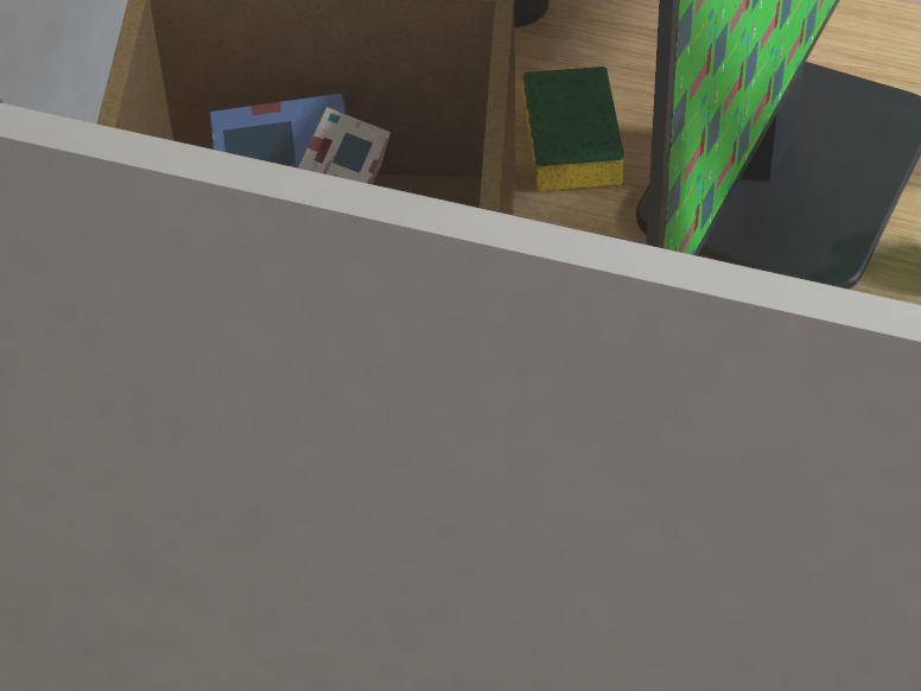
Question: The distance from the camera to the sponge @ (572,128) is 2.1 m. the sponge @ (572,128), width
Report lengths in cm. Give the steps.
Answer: Depth: about 210.0 cm (from the question)
Endpoints: (529, 131), (618, 124)
Apparent span = sqrt((618 - 529)^2 + (131 - 124)^2) = 89 px
Focal length: about 2180 px
True span = depth * apparent span / focal length = 210.0 * 89 / 2180 = 8.6 cm
